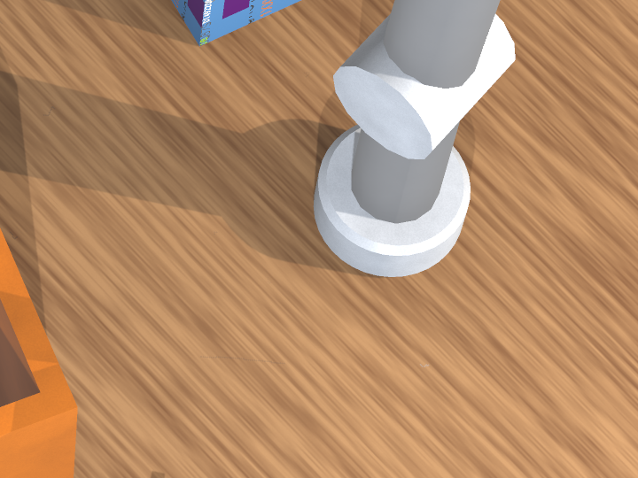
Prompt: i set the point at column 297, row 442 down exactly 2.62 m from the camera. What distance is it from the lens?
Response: The depth of the point at column 297, row 442 is 2.62 m.

